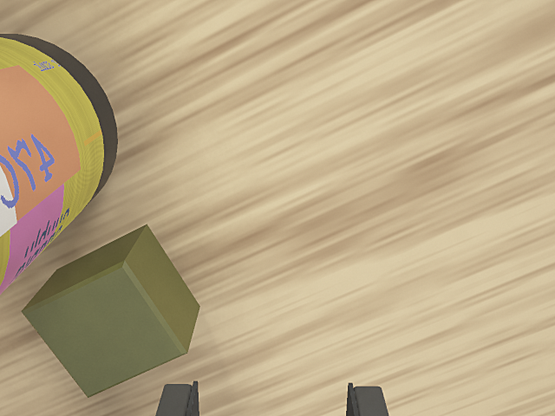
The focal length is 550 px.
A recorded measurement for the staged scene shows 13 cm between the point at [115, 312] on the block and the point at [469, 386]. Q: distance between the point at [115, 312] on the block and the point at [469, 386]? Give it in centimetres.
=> A straight line from the point at [115, 312] on the block to the point at [469, 386] would be 13 cm long.
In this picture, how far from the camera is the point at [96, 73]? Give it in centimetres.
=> The point at [96, 73] sits 16.6 cm from the camera.
